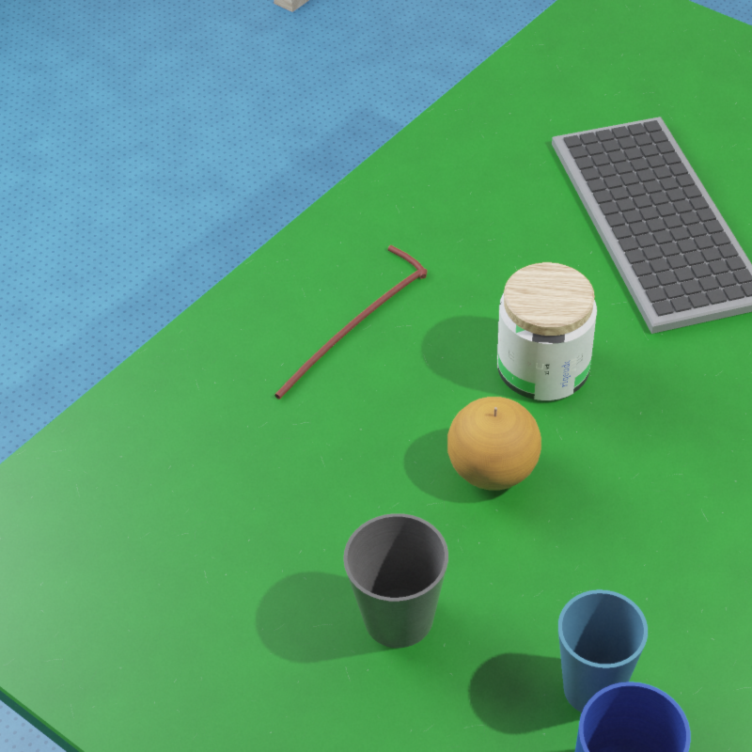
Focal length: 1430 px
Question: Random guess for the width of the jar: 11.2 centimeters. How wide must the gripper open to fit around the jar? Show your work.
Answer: Distance ≈ 130.1 cm
Endpoints: (498, 329), (593, 333)
Size in the image = √((593 − 498)² + (333 − 329)²) = 95 px
Real size = distance × size in the image / focal length = 130.1 × 95 / 1430 = 8.6 cm
